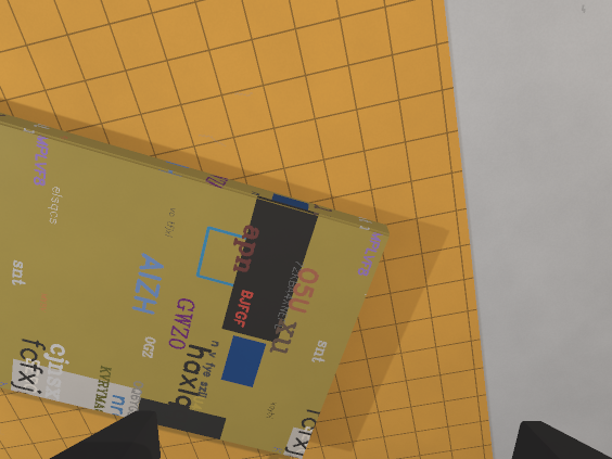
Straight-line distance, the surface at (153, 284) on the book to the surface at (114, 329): 0.033 m.
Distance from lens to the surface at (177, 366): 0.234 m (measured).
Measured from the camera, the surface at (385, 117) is 0.2 m away.
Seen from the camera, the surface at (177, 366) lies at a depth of 0.234 m.
